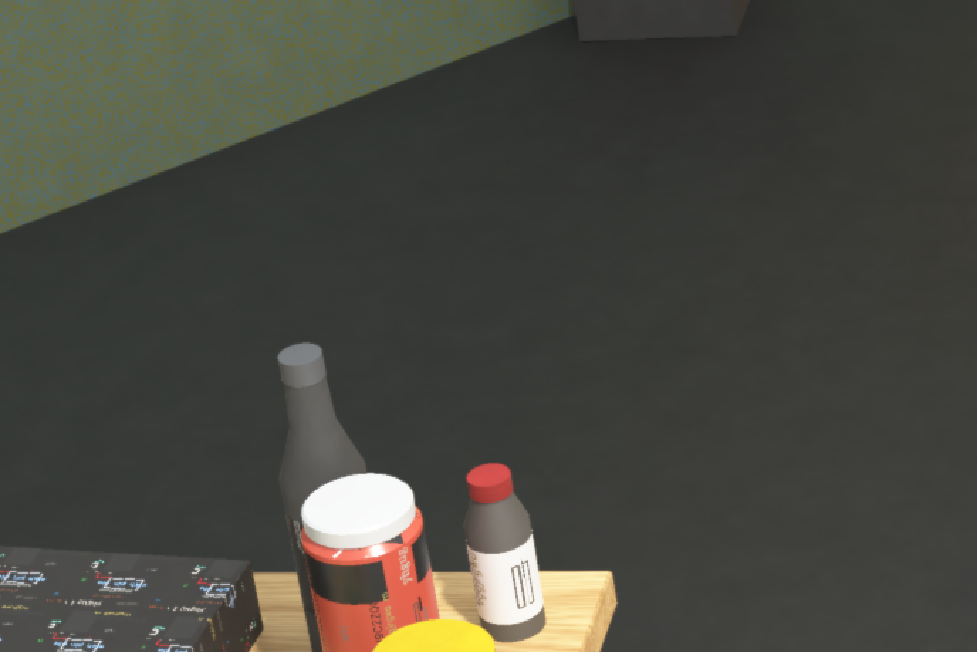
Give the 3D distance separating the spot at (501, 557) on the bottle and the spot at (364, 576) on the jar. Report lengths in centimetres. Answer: Measured in 3D, the distance from the spot at (501, 557) on the bottle to the spot at (364, 576) on the jar is 13 centimetres.
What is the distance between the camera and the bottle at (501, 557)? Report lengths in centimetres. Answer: The camera sees the bottle at (501, 557) at a depth of 341 centimetres.
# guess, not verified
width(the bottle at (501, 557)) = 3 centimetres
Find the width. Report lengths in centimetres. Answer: The true width of the bottle at (501, 557) is 4 centimetres.
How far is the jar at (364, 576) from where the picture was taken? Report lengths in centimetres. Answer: Measured from the camera, the jar at (364, 576) is 332 centimetres away.
